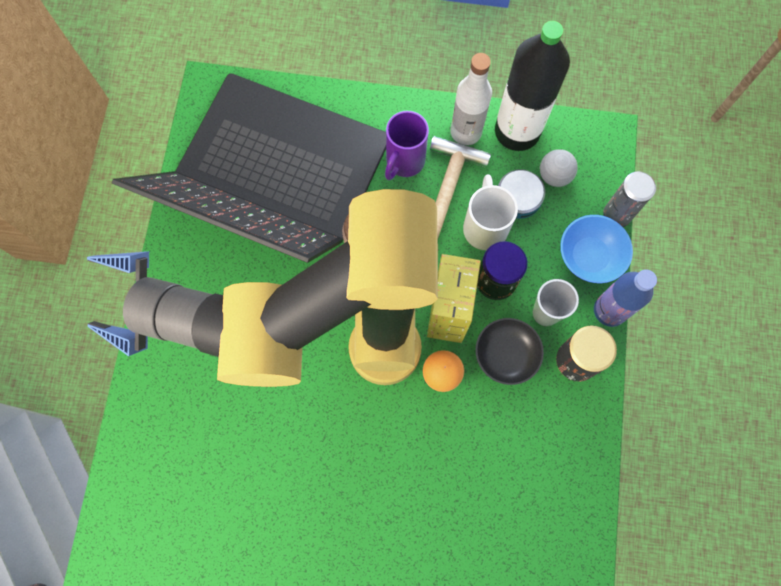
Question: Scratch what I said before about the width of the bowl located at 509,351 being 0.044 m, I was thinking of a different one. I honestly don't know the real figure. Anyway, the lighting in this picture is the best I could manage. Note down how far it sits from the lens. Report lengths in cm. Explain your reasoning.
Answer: Real size ≈ 11.4 cm
Opposite edges: (476, 351), (543, 351)
Size in pixels = 543 − 476 = 67 px
Focal length ≈ 740 px
Depth = focal length × real size ÷ size in pixels = 740 × 11.4 ÷ 67 = 125.9 cm
